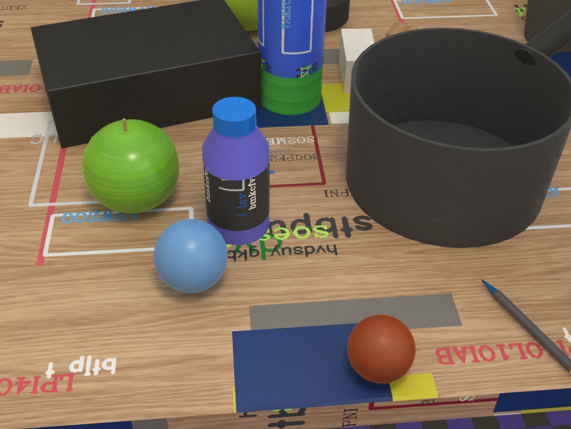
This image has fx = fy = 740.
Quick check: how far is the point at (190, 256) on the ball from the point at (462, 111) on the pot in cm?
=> 31
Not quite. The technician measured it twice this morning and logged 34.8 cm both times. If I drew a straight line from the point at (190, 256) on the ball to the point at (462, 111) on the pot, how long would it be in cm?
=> 34.8
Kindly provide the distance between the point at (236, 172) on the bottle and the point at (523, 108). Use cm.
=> 30.2
